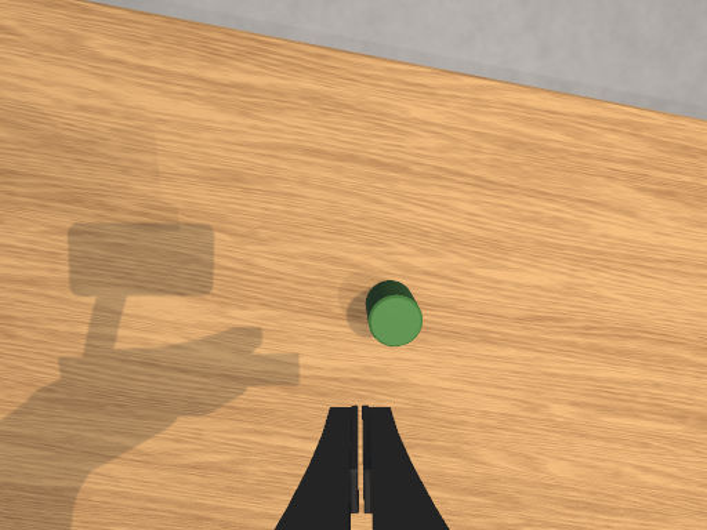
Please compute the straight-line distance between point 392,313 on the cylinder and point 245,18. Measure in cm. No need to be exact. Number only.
81
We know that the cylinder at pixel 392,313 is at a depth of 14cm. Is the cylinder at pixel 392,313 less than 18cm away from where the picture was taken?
yes
